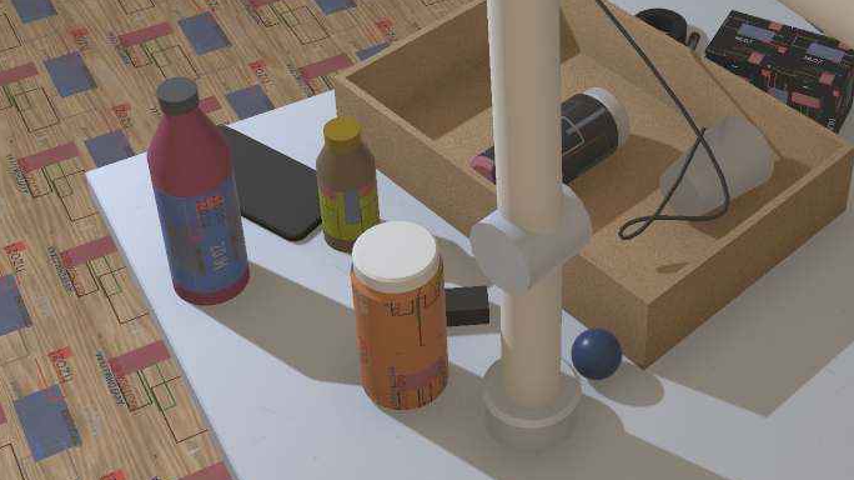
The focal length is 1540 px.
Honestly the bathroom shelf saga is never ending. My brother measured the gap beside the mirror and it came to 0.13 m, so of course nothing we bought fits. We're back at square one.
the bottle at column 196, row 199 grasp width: 0.061 m
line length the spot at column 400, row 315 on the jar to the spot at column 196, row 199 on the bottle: 0.199 m
